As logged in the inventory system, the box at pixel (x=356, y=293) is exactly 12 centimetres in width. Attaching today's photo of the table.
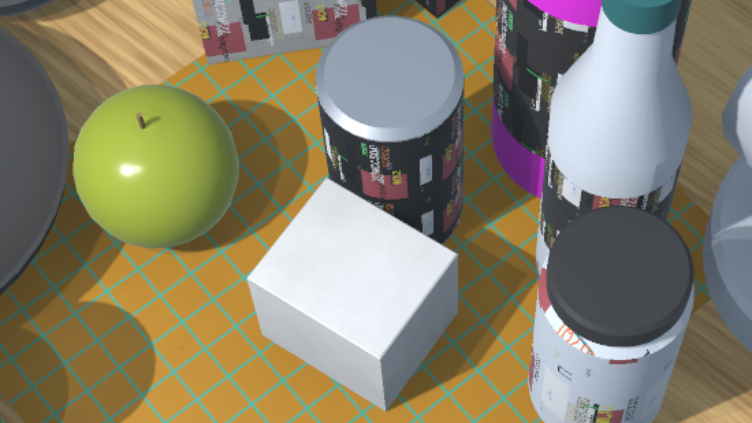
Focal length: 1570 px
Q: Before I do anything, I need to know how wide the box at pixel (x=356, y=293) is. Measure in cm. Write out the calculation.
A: True size ≈ 12.0 cm, as given
Answer: 12.0 cm
